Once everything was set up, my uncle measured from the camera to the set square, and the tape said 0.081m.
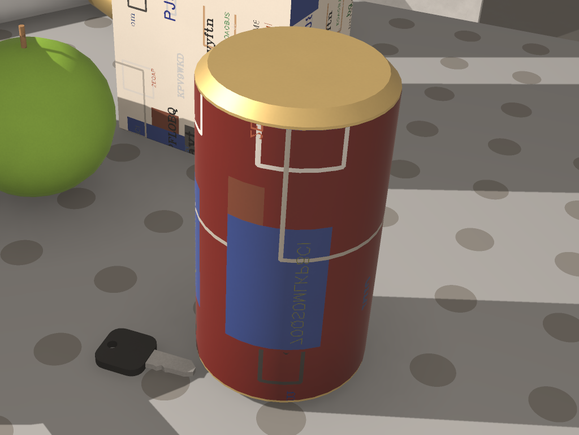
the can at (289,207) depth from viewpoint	0.277m
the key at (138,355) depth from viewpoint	0.343m
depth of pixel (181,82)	0.447m
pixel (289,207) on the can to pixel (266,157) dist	0.018m
